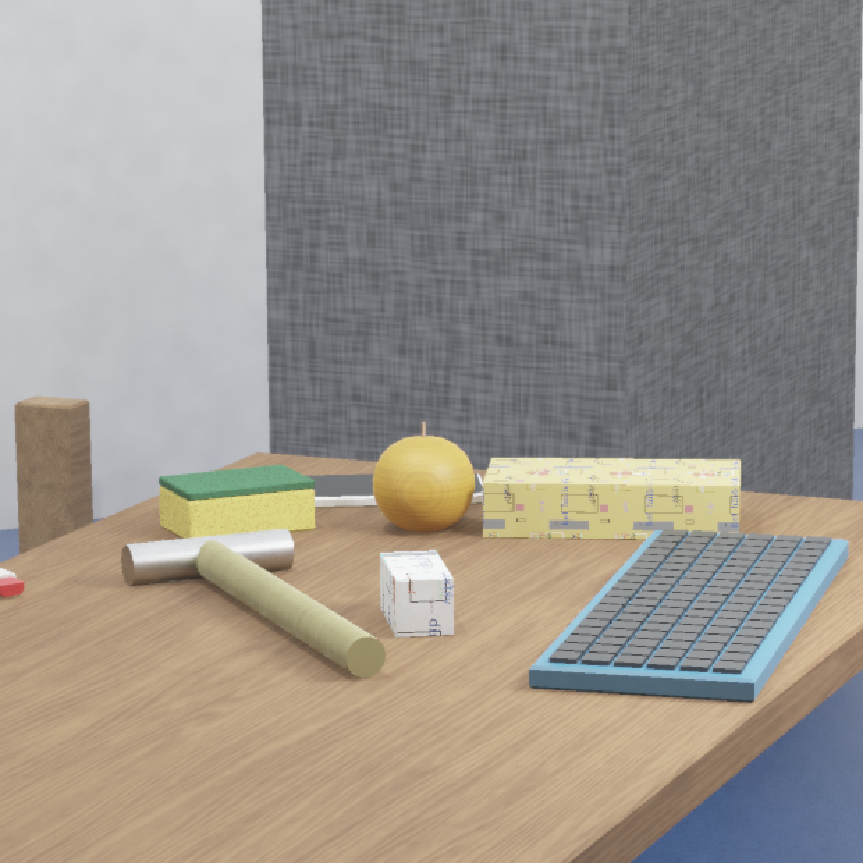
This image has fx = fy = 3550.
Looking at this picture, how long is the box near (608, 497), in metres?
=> 0.17 m
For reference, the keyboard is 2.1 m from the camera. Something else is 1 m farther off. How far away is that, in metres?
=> 3.1 m
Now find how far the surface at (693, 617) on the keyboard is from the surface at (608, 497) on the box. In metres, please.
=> 0.28 m
